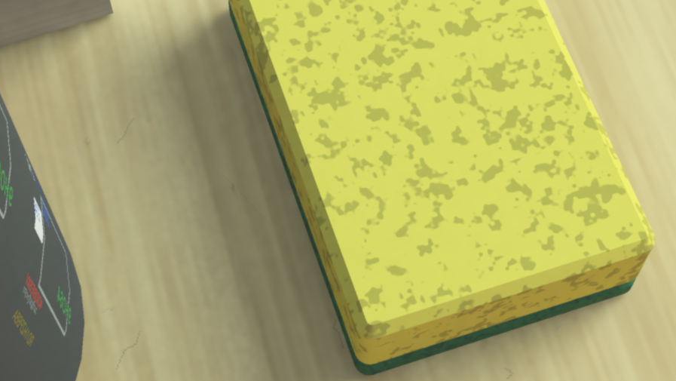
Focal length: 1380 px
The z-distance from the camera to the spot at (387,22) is 11 in.
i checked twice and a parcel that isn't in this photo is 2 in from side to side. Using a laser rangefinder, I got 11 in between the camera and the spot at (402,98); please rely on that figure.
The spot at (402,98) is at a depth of 11 in.
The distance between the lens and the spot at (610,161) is 11 in.
